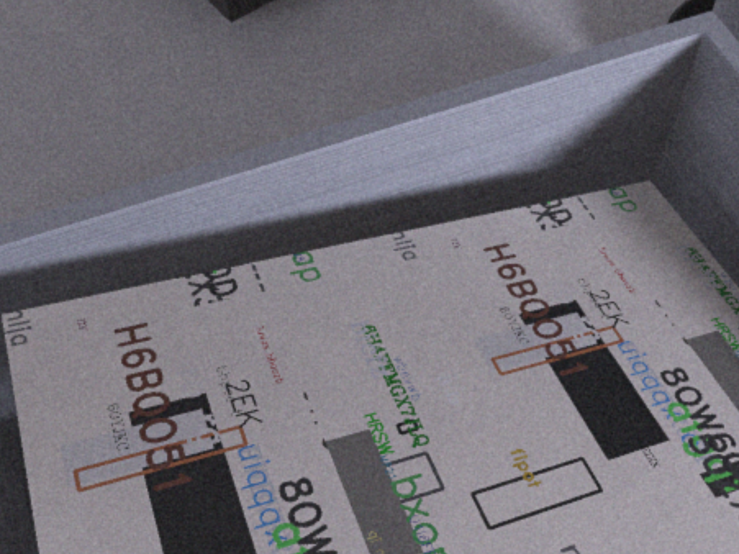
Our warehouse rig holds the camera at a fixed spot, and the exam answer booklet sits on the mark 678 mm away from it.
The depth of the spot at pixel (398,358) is 347 mm.
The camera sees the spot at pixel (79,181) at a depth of 600 mm.
